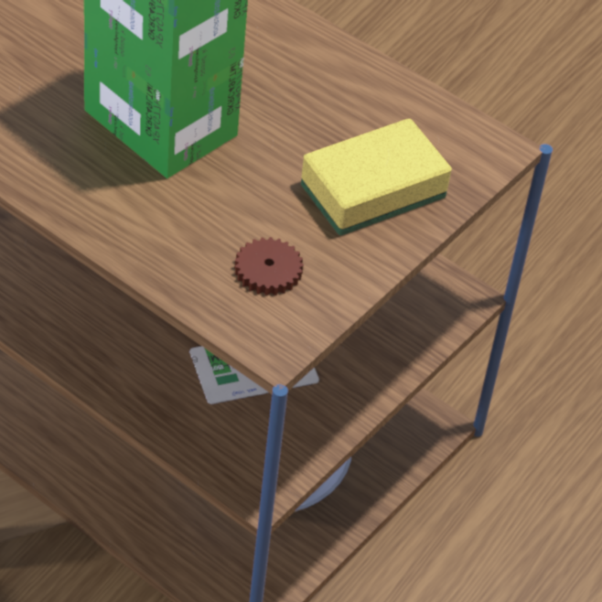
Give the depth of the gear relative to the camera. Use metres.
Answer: Maybe 1.34 meters.
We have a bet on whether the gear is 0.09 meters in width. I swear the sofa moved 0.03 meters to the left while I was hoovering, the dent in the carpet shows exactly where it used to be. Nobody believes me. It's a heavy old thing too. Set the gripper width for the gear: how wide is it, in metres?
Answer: Approximately 0.05 meters.
